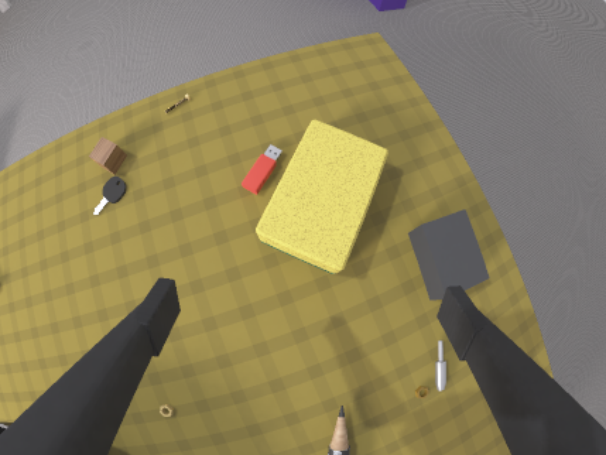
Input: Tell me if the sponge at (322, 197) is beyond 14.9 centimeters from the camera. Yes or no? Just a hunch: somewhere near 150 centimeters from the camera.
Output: yes
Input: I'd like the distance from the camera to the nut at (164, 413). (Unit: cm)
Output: The nut at (164, 413) is at a depth of 20.1 centimeters.
